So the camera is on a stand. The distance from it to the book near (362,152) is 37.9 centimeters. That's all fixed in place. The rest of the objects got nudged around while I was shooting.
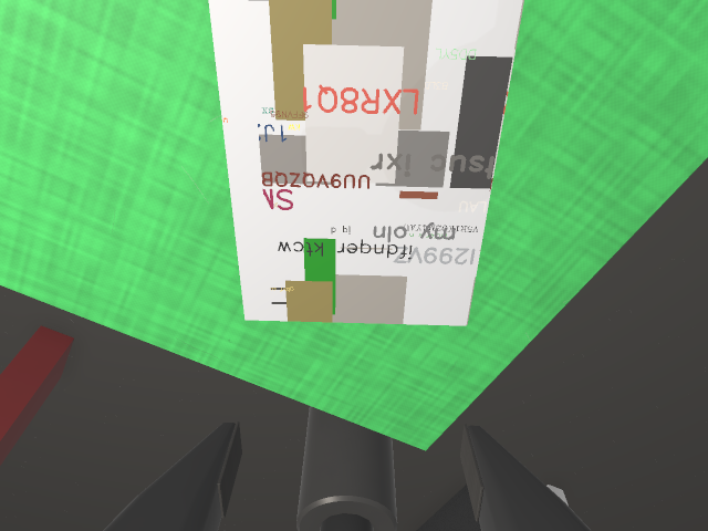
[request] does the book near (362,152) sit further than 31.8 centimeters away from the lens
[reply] Yes.
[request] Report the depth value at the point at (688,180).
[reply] 156.5 centimeters from the camera.
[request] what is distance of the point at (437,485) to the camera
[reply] That's 236.2 centimeters.
